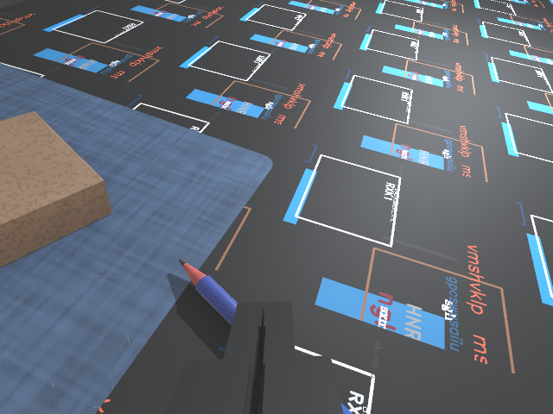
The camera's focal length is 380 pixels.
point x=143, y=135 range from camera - 29.3 cm
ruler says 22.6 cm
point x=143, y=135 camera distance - 22.6 cm
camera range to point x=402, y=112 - 28.4 cm
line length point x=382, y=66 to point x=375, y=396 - 28.9 cm
